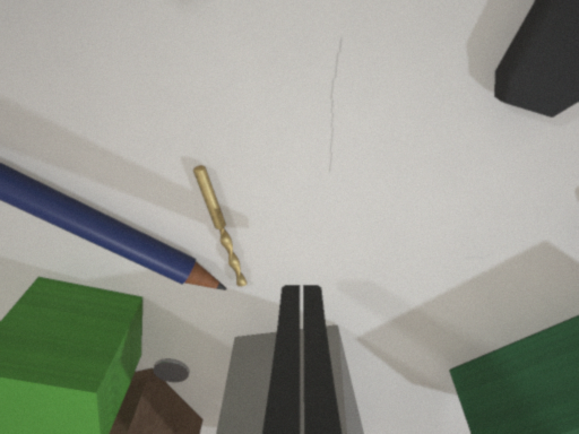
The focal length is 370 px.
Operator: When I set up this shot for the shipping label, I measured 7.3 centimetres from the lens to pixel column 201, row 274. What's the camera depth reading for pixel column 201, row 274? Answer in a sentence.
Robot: It's 7.3 centimetres.
